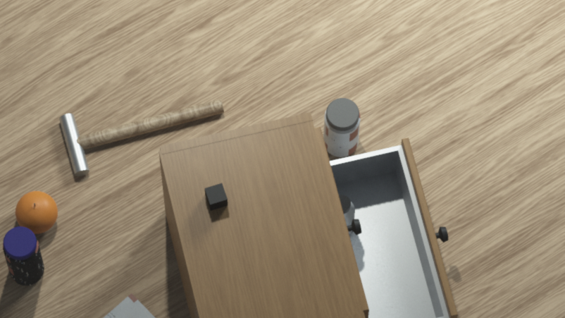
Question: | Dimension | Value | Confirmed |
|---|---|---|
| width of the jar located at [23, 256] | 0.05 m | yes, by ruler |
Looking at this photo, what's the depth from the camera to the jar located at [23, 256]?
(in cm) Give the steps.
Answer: Physical size = 5.0 cm (from the question)
Edges: (6, 260), (40, 251)
Size in pixels = √((40 − 6)² + (260 − 251)²) = 35 px
Focal length ≈ 2720 px
Depth = focal length × physical size / size in pixels = 2720 × 5.0 / 35 = 388.6 cm
